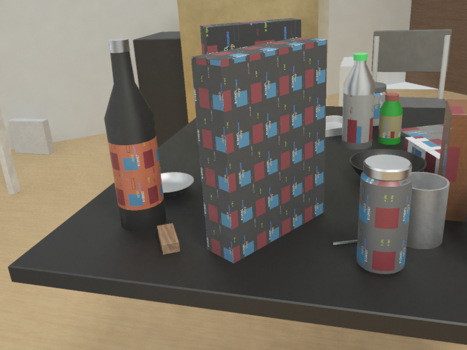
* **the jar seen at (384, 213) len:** 157 mm
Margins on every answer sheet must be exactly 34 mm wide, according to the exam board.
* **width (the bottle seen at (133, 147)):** 74 mm
